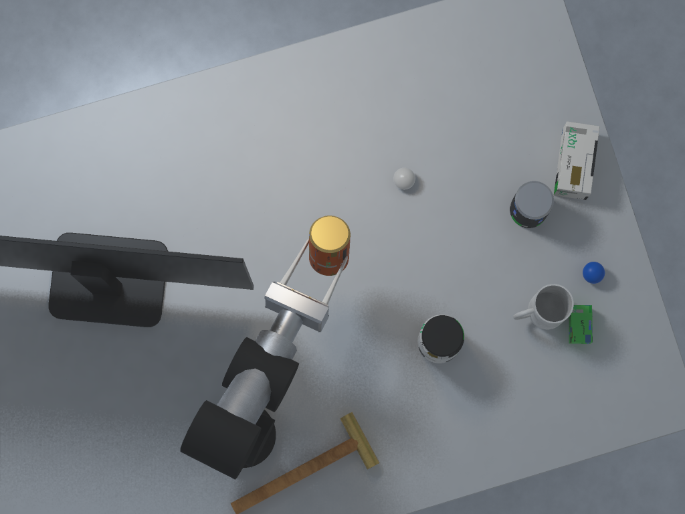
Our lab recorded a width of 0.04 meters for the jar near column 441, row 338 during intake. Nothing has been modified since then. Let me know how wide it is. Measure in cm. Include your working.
True size = 4.0 cm, as given
Answer: 4.0 cm
